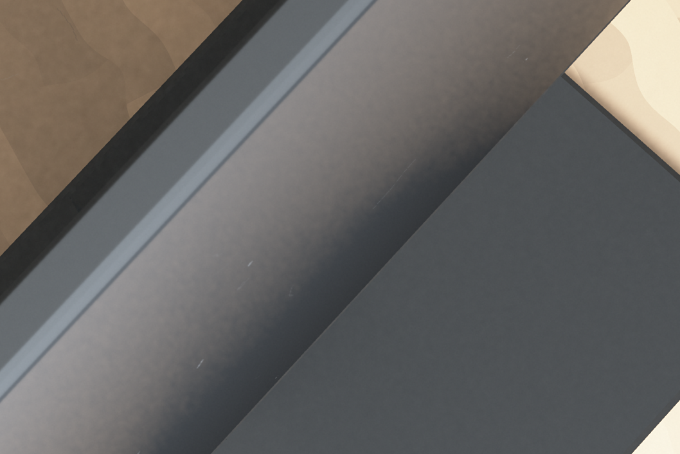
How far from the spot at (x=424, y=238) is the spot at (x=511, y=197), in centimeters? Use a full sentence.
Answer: Between the spot at (x=511, y=197) and the spot at (x=424, y=238), the distance is 2.7 cm.
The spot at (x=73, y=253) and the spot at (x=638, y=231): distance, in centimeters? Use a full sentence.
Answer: From the spot at (x=73, y=253) to the spot at (x=638, y=231) it is 42.1 cm.
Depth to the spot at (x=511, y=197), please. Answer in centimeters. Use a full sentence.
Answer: The spot at (x=511, y=197) is at a depth of 75.4 cm.
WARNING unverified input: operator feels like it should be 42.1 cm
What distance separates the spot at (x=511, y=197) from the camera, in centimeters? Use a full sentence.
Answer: The camera is separated from the spot at (x=511, y=197) by 75.4 cm.
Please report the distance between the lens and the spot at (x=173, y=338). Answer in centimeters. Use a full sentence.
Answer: The camera depth at the spot at (x=173, y=338) is 44.8 cm.
